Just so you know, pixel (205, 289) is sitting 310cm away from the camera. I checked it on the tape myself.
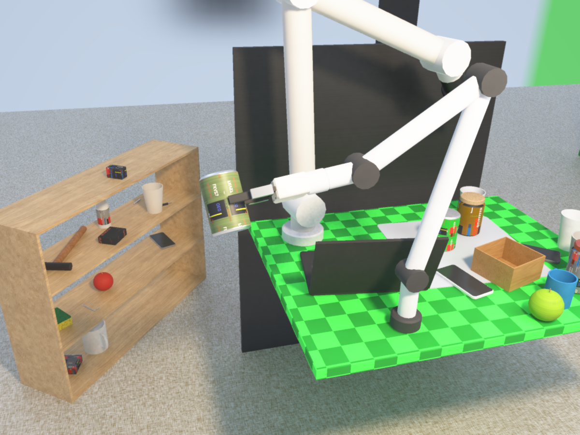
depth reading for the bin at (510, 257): 186.1cm
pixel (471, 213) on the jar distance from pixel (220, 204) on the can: 115cm
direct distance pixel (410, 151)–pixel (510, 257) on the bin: 71cm
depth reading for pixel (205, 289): 310cm
